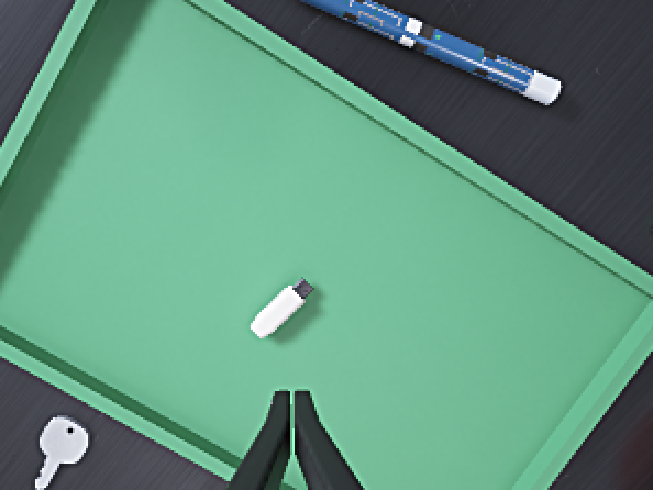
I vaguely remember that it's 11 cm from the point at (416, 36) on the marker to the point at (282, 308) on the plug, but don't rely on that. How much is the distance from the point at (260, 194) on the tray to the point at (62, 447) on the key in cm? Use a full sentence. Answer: As the crow flies, the point at (260, 194) on the tray to the point at (62, 447) on the key is 17 cm.
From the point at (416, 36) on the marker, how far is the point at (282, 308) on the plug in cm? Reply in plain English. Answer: Straight-line distance, the point at (416, 36) on the marker to the point at (282, 308) on the plug: 14.1 cm.
